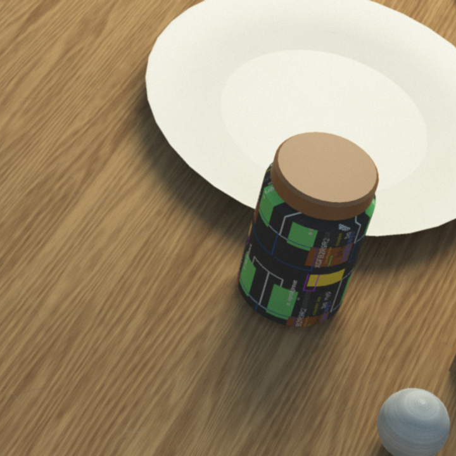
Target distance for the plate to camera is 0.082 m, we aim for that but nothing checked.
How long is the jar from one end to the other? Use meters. 0.123 m
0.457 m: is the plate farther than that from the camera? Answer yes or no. yes
